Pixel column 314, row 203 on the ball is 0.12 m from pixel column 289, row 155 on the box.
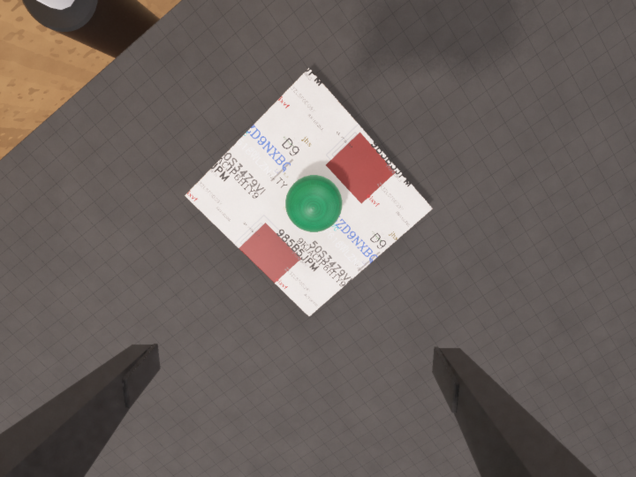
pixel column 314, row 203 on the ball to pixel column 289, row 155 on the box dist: 0.12 m
